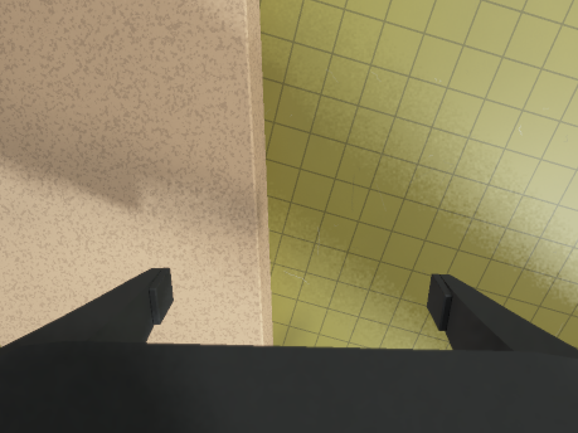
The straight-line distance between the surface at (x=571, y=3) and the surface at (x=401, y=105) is 7.1 centimeters.
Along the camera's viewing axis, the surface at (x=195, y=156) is 17.2 centimeters out.
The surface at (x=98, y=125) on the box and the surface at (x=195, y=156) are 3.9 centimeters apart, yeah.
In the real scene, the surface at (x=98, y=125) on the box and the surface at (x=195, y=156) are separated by 3.9 centimeters, point to point.
